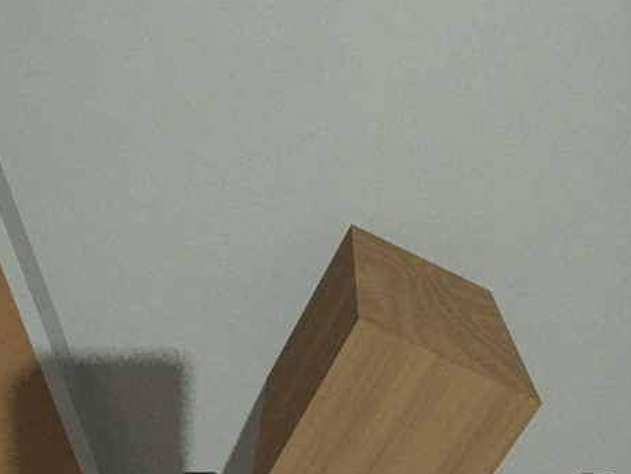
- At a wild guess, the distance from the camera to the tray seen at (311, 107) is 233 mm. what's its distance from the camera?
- about 214 mm
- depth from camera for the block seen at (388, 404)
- about 176 mm
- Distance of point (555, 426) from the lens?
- about 249 mm
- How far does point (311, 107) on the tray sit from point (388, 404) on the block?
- about 84 mm
